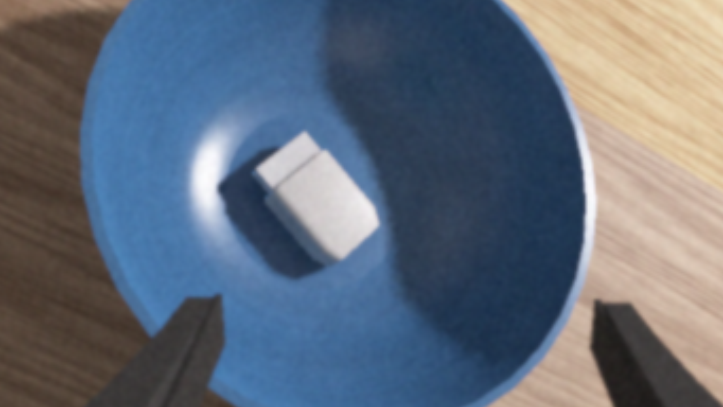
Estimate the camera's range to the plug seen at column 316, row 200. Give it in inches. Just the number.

10.6

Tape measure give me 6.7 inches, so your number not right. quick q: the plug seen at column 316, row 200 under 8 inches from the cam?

Yes

